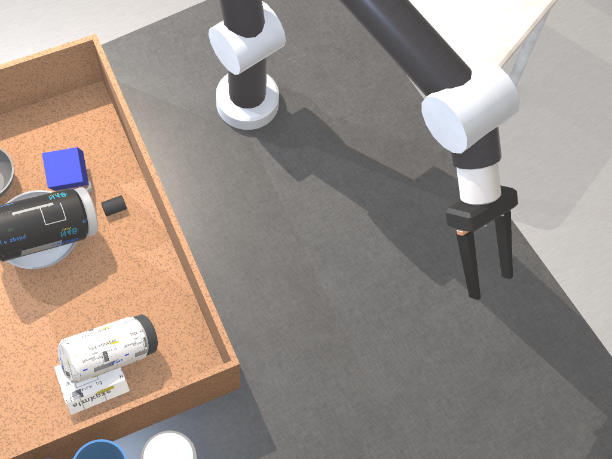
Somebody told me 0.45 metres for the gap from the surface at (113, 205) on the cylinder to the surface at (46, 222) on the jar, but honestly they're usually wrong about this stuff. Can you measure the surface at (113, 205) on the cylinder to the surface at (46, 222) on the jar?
My estimate is 0.144 metres.
